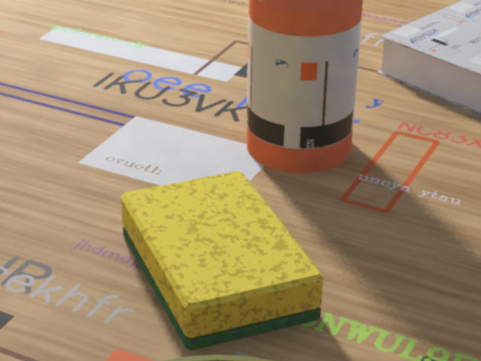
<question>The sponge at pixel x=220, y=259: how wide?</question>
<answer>71 millimeters</answer>
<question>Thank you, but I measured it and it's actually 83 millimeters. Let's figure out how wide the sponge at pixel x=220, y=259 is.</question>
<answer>83 millimeters</answer>
